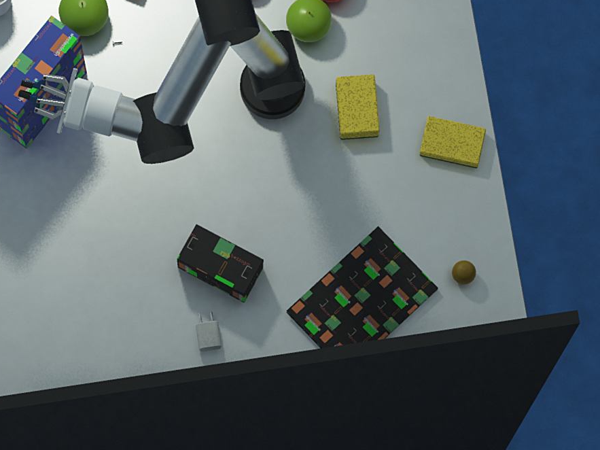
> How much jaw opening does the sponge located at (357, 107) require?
The sponge located at (357, 107) has a width of 0.06 m.
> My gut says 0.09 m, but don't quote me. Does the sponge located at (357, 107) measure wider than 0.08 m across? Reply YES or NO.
NO
